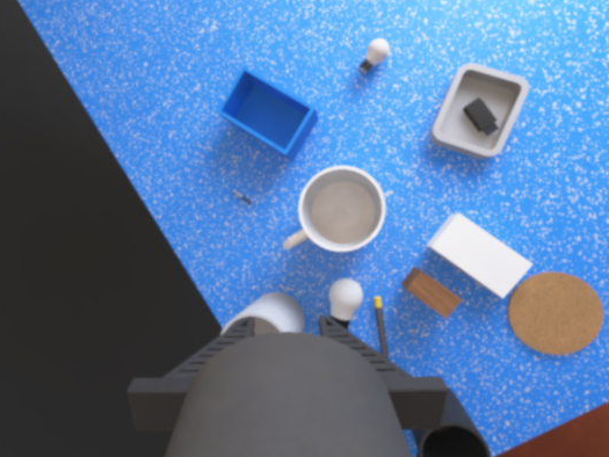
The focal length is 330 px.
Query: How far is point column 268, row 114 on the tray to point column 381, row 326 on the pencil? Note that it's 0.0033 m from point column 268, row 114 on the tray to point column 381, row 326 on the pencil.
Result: Roughly 0.314 m. The 0.0033 m figure must have the wrong number or unit.
